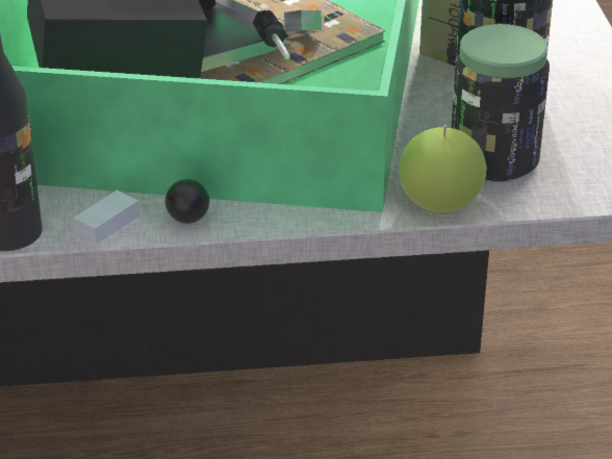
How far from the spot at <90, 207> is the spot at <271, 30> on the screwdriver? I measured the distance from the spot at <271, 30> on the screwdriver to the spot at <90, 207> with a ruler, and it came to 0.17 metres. 0.17 metres
